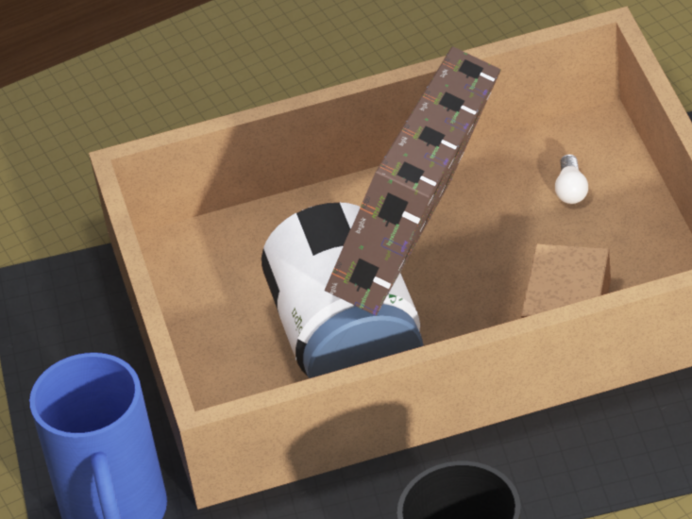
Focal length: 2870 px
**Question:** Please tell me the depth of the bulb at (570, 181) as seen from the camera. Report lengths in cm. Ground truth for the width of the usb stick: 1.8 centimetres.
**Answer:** 192 centimetres

